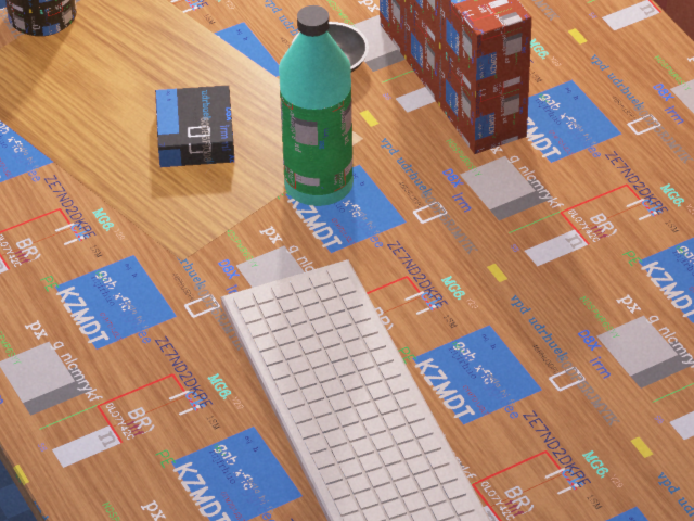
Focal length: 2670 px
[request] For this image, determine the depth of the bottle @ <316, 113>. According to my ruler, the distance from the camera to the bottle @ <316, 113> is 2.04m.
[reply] 2.04m
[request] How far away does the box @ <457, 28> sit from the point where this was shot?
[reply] roughly 2.09m
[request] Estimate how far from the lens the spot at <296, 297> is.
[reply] roughly 2.03m
